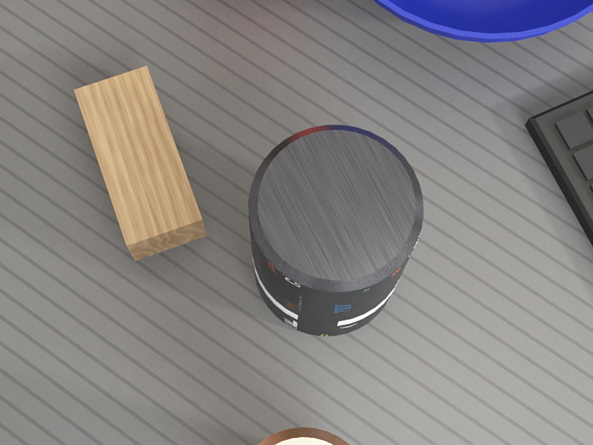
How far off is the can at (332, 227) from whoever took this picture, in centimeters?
Around 42 centimetres.

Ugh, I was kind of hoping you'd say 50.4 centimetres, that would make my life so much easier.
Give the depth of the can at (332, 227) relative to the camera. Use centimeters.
Around 42 centimetres.

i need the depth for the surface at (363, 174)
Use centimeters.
Around 42.7 centimetres.

